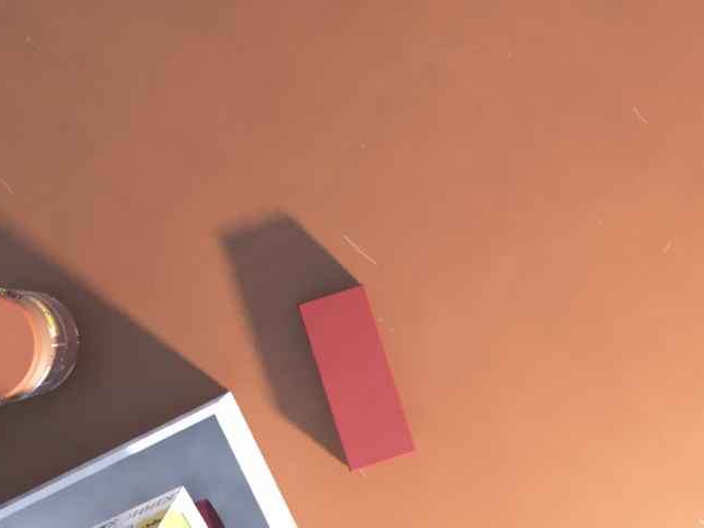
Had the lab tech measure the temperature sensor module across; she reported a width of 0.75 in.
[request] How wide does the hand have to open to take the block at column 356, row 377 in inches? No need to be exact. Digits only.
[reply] 2
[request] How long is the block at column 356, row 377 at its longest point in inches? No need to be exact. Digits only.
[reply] 5
